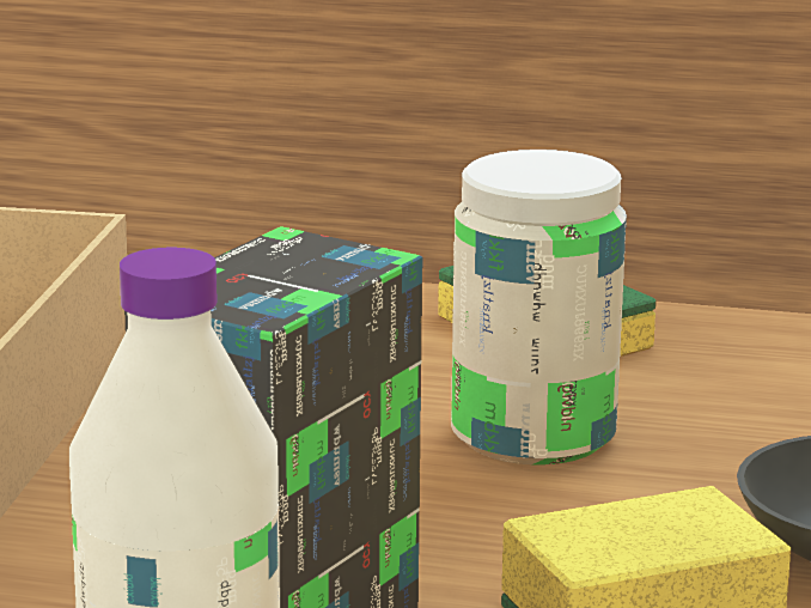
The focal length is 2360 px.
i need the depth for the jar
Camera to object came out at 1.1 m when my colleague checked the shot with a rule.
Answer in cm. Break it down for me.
Depth: about 110.0 cm (as stated)
There's nothing to calculate: the depth is 110.0 cm.
